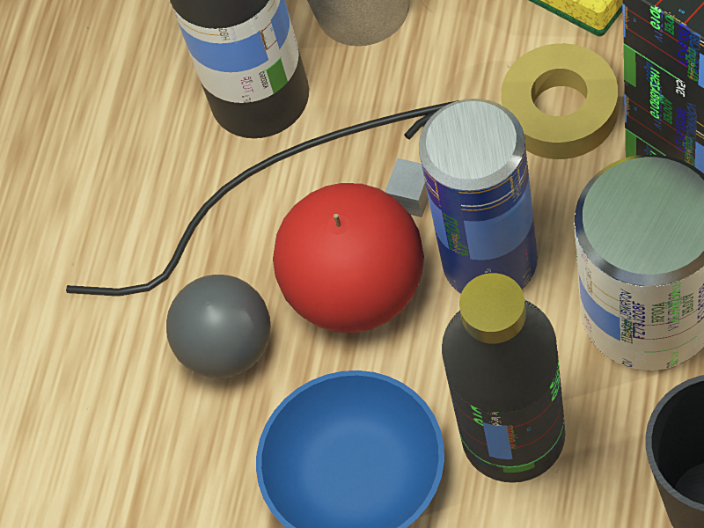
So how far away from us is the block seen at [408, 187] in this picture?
1087 millimeters.
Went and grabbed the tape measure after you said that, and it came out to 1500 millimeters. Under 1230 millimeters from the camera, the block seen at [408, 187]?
No.
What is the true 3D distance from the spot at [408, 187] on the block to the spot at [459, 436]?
202 millimeters.
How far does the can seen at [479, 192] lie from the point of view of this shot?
1320 millimeters.
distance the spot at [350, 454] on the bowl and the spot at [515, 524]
132 millimeters.
